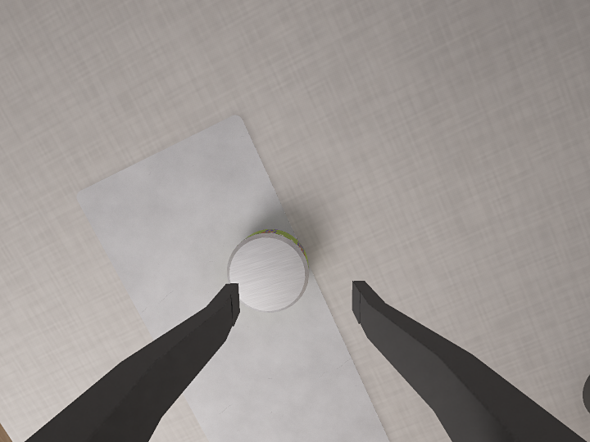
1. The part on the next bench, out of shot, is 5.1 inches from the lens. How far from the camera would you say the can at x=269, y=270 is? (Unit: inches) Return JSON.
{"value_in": 9.3}
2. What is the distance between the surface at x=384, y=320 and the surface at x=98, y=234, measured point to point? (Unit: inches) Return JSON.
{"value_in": 12.6}
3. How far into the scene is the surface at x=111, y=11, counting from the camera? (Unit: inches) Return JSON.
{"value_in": 9.7}
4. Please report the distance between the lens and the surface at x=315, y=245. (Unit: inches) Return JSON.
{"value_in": 10.6}
